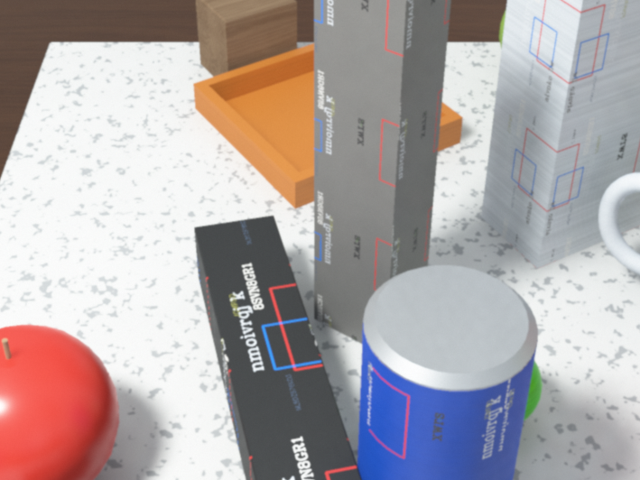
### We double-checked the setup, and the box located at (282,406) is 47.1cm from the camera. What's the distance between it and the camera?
47.1cm

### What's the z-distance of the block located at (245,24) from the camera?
69.2cm

